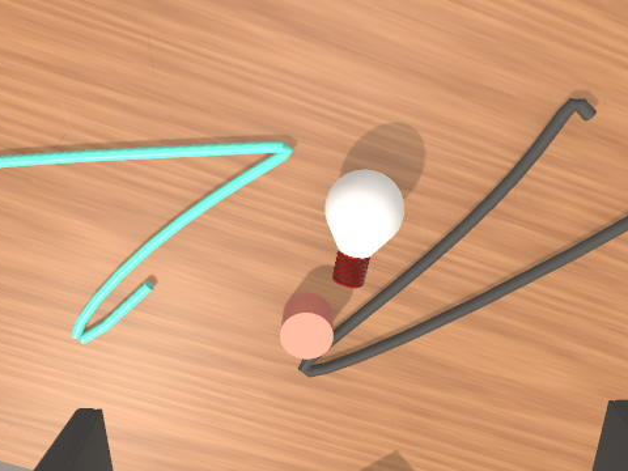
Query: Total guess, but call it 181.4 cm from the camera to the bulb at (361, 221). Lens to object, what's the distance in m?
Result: around 0.208 meters
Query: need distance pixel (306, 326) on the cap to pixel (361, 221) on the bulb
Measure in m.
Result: around 0.057 meters
